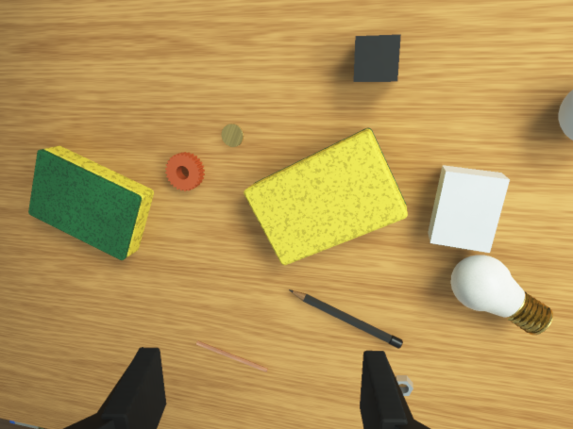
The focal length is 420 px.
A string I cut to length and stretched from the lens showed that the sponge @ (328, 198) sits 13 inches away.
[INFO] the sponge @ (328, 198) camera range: 13 inches
